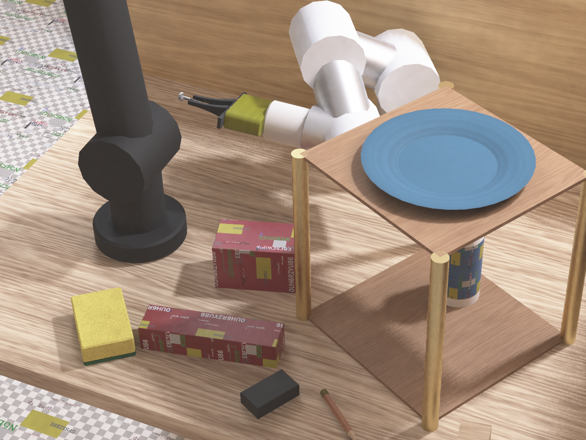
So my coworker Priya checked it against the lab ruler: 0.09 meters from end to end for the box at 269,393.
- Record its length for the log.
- 0.09 meters, as you mentioned.
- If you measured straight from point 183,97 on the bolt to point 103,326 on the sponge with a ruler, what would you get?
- It comes to 0.48 meters.
